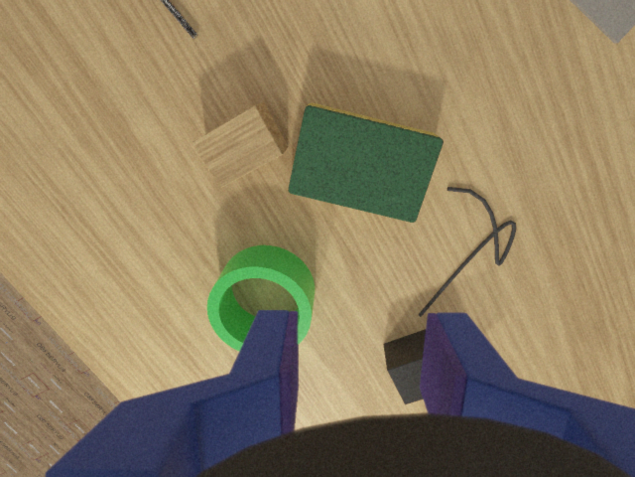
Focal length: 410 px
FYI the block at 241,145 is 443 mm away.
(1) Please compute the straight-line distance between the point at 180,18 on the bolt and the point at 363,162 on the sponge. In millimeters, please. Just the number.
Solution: 250
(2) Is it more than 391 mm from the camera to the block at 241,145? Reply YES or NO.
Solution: YES
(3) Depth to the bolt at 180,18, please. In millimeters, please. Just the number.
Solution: 436
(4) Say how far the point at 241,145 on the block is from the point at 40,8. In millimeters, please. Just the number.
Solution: 271
